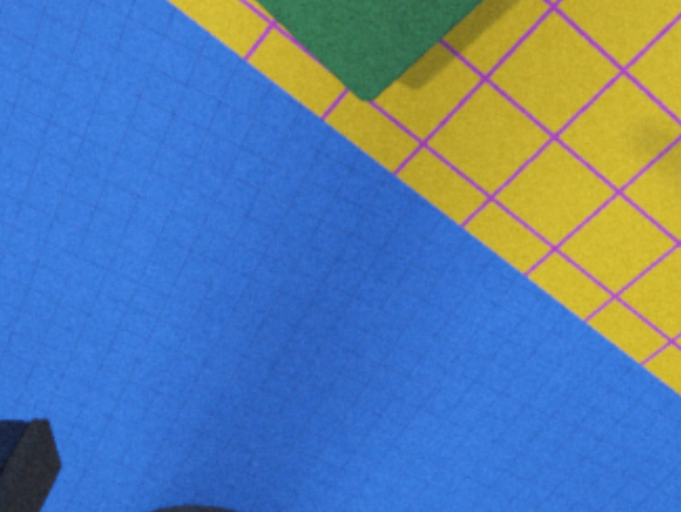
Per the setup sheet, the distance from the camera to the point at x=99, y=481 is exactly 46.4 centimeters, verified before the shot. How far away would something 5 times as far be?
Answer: 232 centimeters
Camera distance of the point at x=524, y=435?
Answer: 41.4 centimeters
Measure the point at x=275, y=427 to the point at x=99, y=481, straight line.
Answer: 9.9 centimeters
